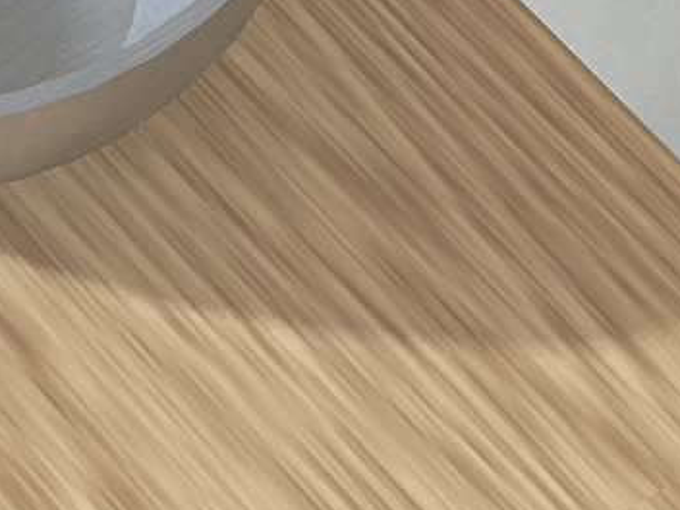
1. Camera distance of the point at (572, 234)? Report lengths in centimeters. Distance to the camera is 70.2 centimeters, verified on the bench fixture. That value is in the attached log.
70.2 centimeters
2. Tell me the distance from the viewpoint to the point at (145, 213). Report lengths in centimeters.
70.6 centimeters
